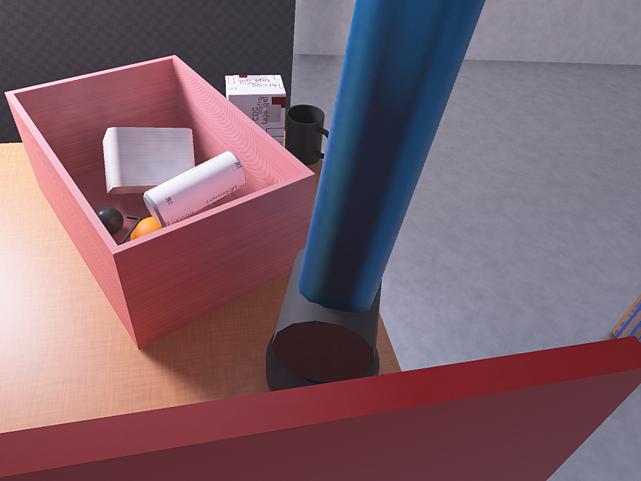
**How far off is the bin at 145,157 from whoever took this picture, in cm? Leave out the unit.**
72.4

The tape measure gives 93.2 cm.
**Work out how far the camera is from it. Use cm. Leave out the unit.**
93.2

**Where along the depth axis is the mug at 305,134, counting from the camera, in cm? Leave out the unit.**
116.8

